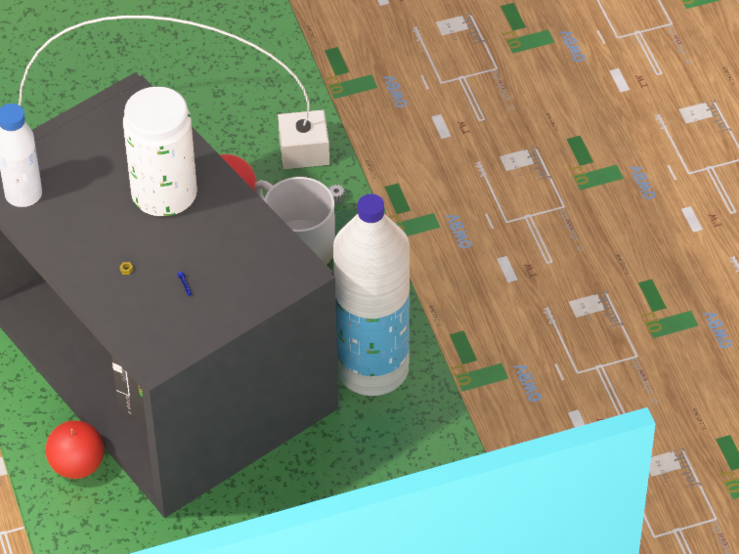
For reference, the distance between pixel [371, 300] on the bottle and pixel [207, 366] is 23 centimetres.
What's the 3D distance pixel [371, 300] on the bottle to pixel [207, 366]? 23 centimetres
